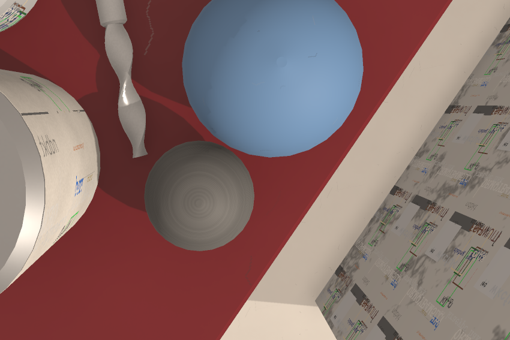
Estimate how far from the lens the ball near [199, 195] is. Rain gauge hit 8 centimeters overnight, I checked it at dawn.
25.2 centimeters.

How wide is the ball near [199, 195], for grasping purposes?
4.1 centimeters.

